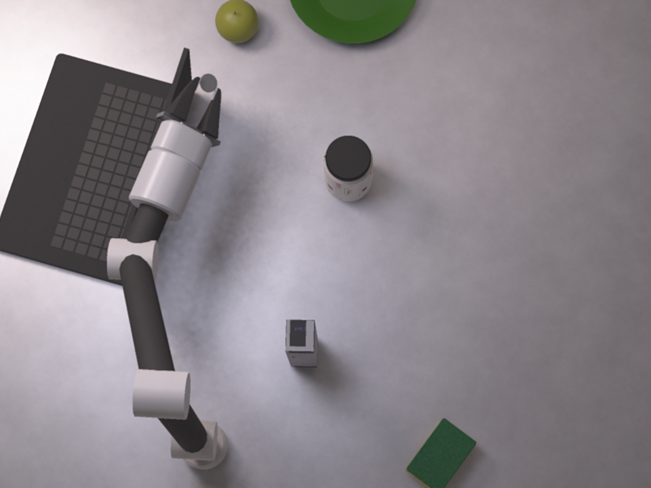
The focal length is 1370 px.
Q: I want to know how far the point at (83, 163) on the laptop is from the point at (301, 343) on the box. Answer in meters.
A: In the real scene, the point at (83, 163) on the laptop and the point at (301, 343) on the box are separated by 0.48 meters, point to point.
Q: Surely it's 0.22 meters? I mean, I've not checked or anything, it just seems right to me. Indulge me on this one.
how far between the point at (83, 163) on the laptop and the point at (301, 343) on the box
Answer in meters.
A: The 3D distance between the point at (83, 163) on the laptop and the point at (301, 343) on the box comes to 0.48 meters.
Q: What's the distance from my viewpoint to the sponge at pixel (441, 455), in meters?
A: The sponge at pixel (441, 455) is at a depth of 1.93 meters.
